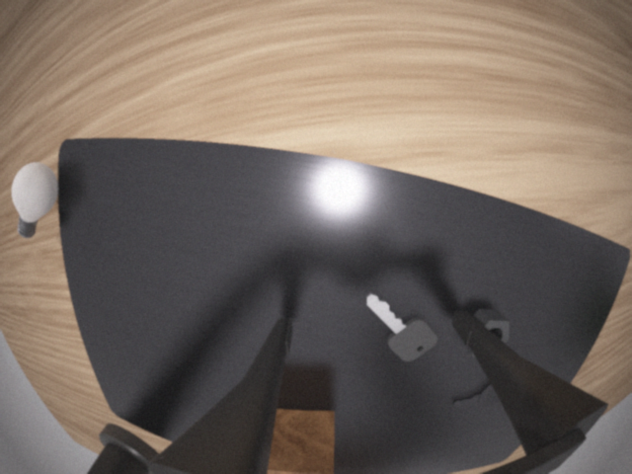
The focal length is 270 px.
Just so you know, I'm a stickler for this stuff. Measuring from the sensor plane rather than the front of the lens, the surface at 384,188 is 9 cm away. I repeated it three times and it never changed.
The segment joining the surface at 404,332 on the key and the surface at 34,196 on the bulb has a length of 18 cm.
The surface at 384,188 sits 9 cm from the camera.
